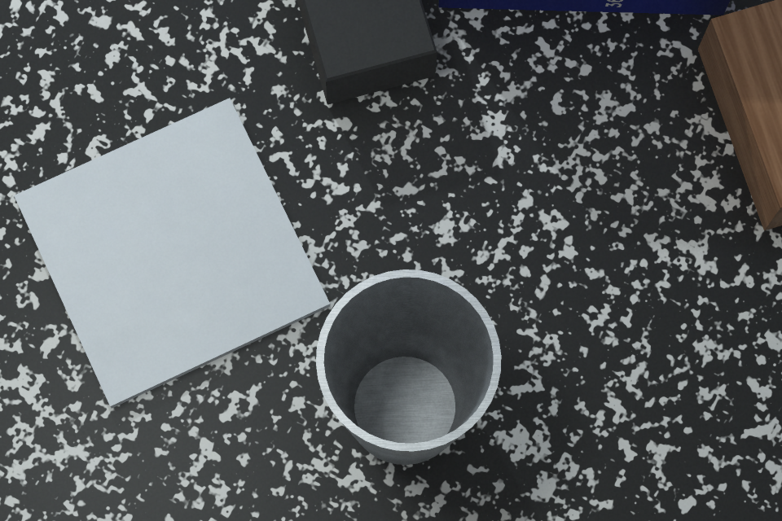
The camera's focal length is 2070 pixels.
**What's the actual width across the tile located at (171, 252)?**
0.103m

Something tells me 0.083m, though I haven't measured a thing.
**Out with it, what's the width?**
It measures about 0.103m.

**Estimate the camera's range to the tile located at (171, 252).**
The depth is 0.891m.

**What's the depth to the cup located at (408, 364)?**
It's about 0.881m away.

